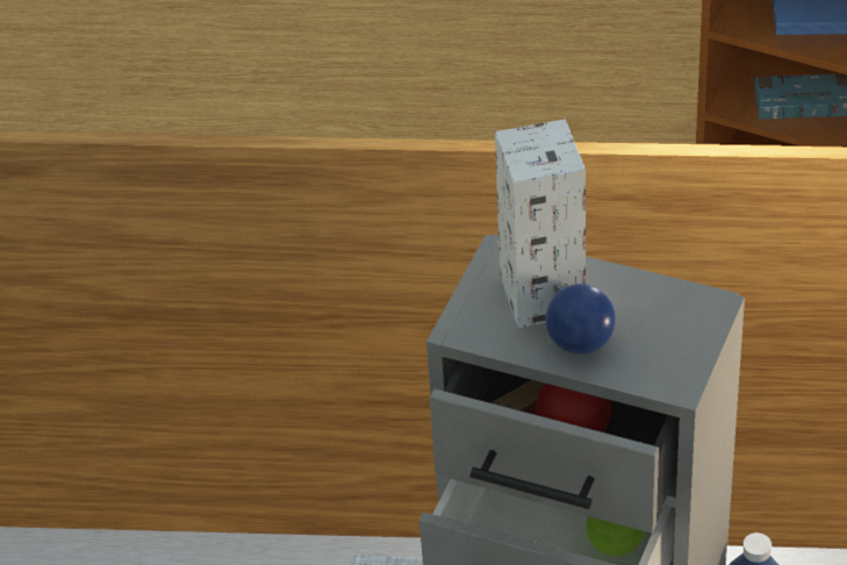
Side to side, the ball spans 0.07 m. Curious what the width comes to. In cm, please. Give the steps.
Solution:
True size = 7.0 cm (from the question)
So the width is 7.0 cm.
